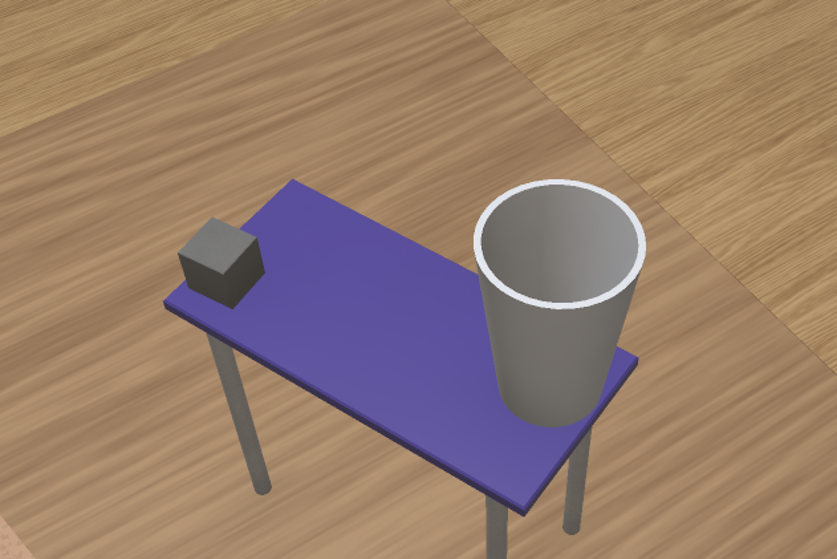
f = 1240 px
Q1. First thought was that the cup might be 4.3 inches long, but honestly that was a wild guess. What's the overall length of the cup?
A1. ~4.2 inches.

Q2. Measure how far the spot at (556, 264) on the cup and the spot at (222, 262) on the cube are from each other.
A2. ~6.2 inches.

